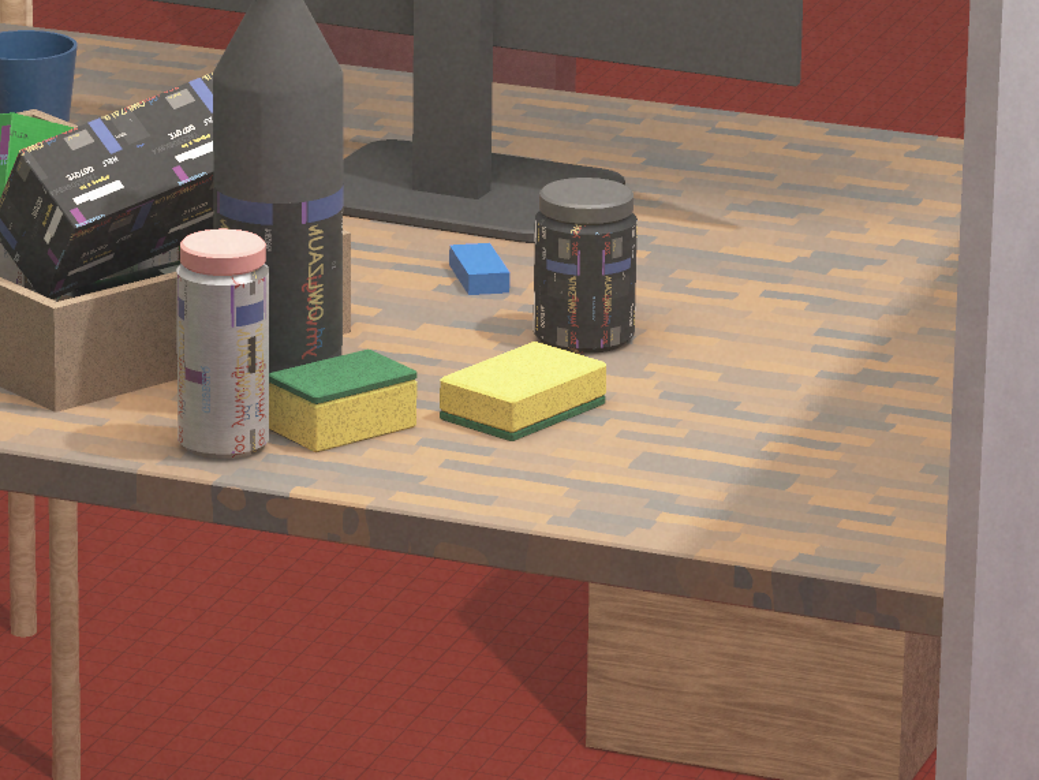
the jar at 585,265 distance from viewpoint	360cm
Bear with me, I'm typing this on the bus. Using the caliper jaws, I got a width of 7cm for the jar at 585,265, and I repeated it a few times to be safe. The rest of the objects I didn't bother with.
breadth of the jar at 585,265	7cm
